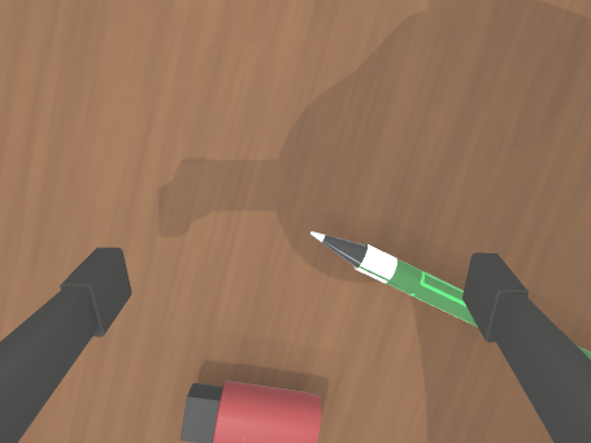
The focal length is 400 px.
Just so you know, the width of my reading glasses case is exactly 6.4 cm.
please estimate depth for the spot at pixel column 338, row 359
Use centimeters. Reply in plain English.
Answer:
Roughly 17 cm.
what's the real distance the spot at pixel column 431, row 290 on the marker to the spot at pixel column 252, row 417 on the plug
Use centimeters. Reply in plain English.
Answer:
Straight line: 8.4 cm.
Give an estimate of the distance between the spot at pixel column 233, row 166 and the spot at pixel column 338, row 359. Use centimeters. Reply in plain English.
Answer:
Roughly 9.1 cm.
